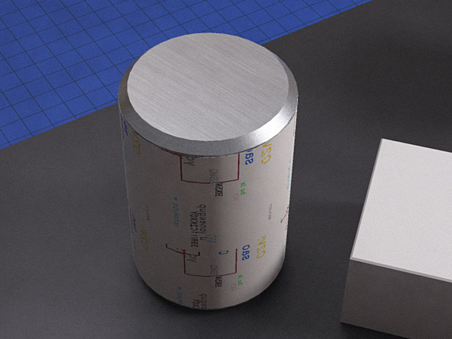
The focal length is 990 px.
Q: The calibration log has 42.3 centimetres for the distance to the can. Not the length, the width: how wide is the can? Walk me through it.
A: Distance ≈ 42.3 cm (from the question)
Edge pixels: (124, 164), (291, 177)
Apparent size = √((291 − 124)² + (177 − 164)²) = 168 px
Actual size = distance × apparent size / focal length = 42.3 × 168 / 990 = 7.2 cm
